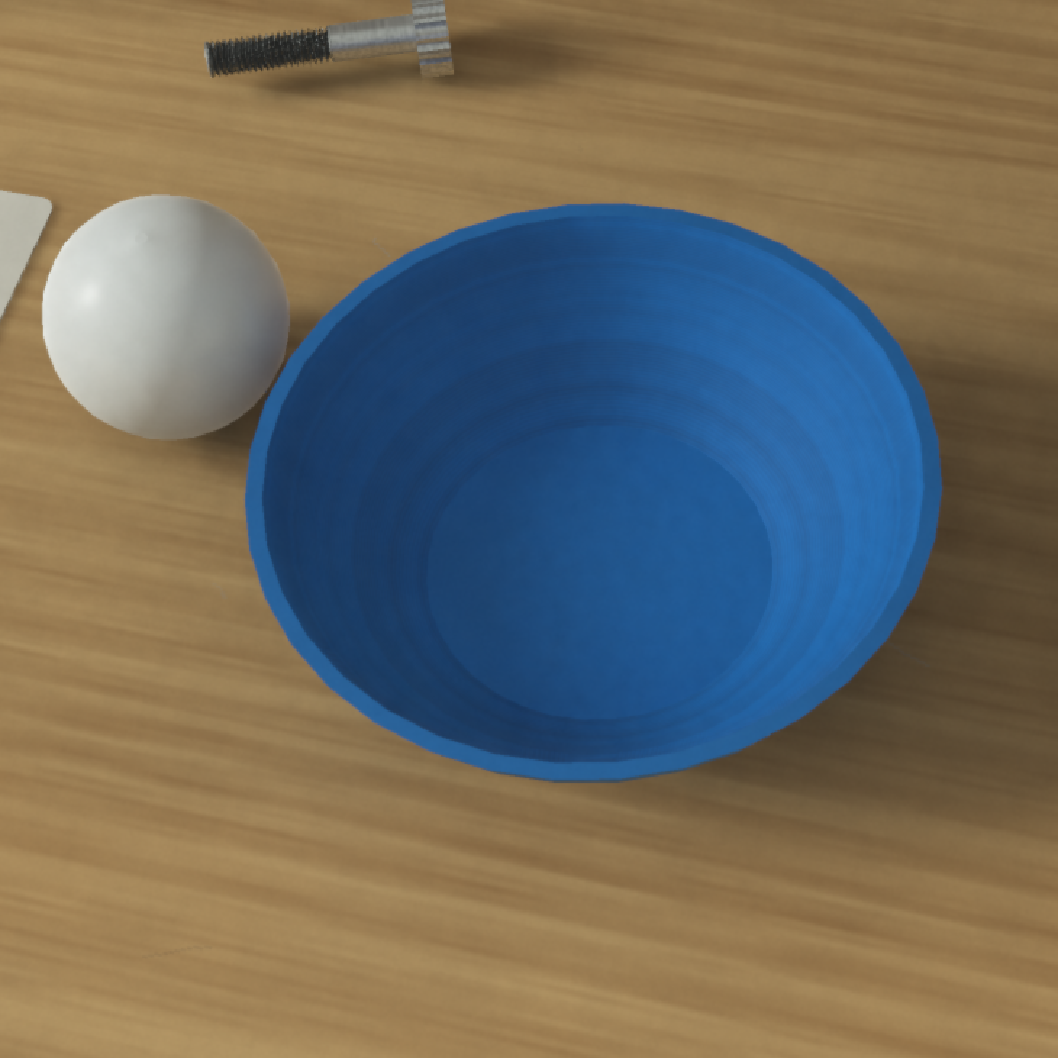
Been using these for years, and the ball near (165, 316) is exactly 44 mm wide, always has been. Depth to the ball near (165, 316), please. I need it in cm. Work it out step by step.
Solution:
Actual span = 4.4 cm (from the question)
Edges: (44, 317), (289, 317)
Apparent span = 289 - 44 = 245 px
Focal length ~ 2330 px
Distance from the camera = focal length * actual span / apparent span = 2330 * 4.4 / 245 = 41.8 cm
